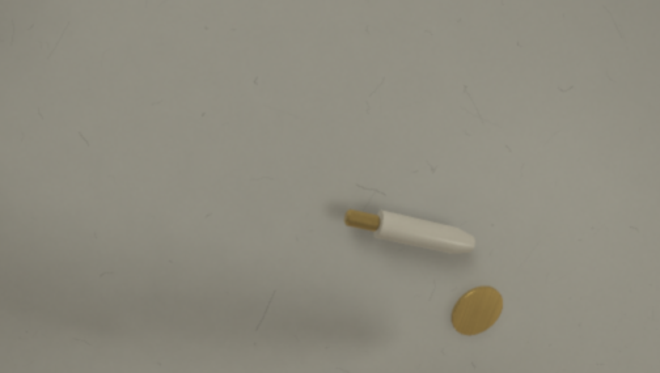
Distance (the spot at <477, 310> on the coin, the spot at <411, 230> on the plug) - 2 inches.
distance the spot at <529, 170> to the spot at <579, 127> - 1 inch.
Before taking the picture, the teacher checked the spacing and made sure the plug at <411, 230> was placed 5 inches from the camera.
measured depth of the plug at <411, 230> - 5 inches.
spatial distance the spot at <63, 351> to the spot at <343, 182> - 6 inches.
